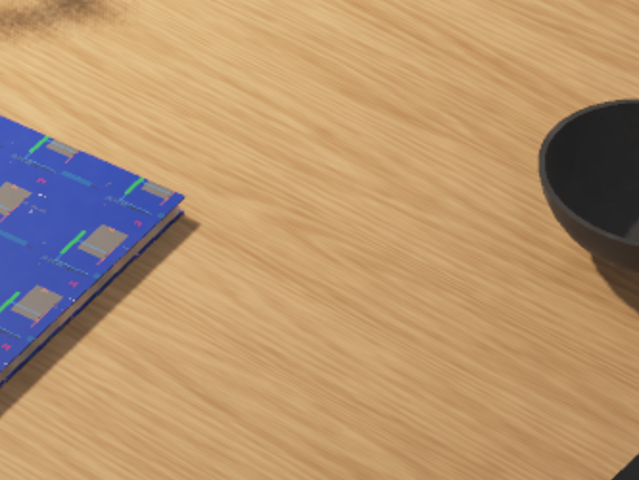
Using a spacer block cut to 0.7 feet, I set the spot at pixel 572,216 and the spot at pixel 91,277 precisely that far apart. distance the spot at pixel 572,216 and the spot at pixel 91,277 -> 0.7 feet
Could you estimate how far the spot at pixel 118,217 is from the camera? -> approximately 5.5 feet
